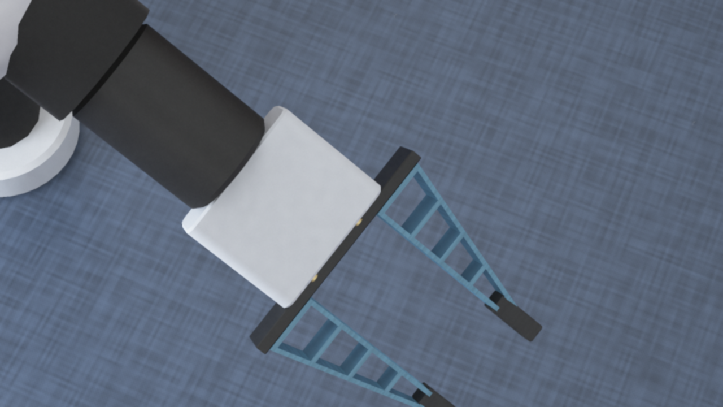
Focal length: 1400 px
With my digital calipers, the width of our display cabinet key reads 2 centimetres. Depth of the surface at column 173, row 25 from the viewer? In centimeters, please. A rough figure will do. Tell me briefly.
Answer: The distance from the camera to the surface at column 173, row 25 is 112 centimetres.
